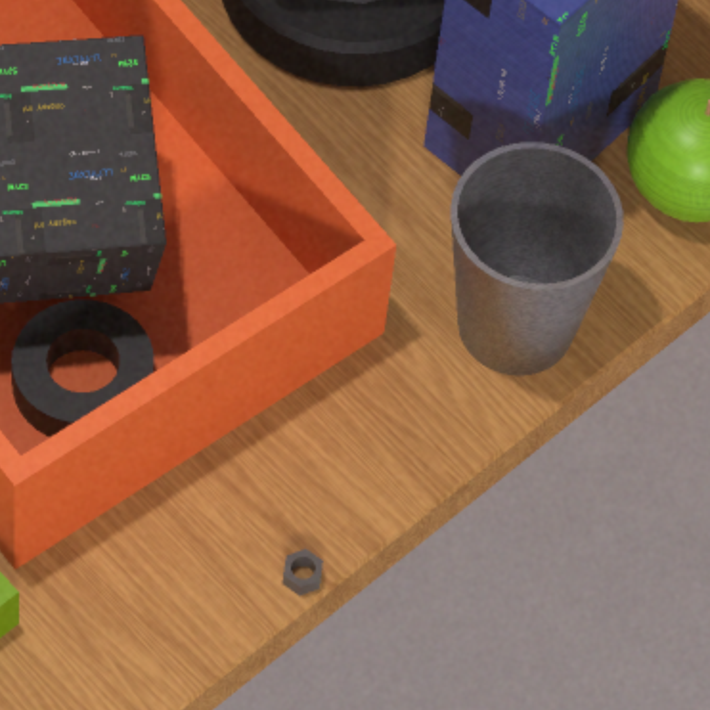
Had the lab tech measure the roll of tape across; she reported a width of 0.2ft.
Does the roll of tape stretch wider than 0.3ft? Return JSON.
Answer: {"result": false}
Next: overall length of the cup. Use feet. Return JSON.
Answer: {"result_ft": 0.3}
